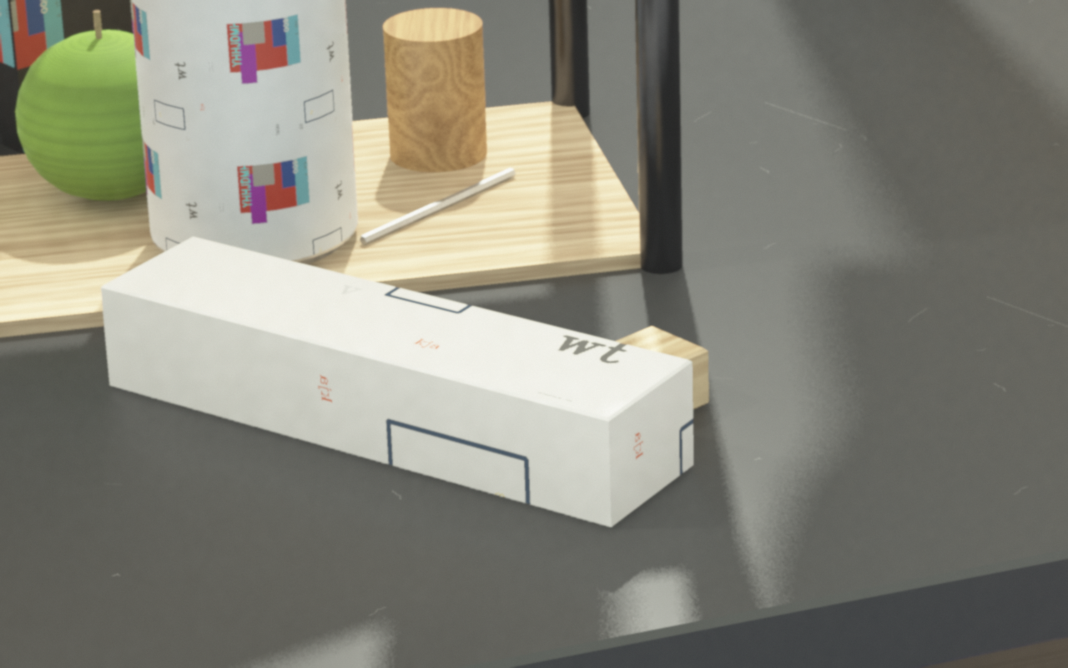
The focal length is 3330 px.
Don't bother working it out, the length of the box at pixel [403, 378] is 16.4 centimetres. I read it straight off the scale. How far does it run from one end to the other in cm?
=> 16.4
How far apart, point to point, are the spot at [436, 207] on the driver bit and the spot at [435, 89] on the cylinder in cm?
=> 4.1
